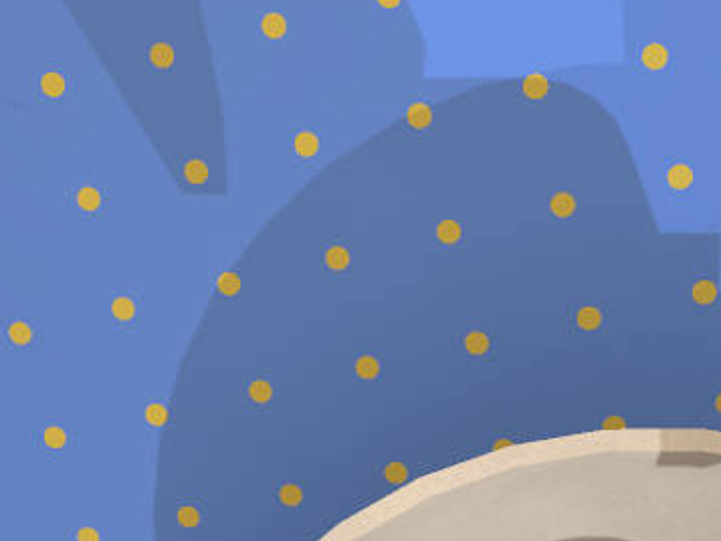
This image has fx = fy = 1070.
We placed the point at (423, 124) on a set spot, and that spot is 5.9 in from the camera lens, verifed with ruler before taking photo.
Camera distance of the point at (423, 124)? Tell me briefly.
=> The z-distance from the camera to the point at (423, 124) is 5.9 in.
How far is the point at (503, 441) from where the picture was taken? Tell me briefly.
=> The point at (503, 441) sits 6.1 in from the camera.
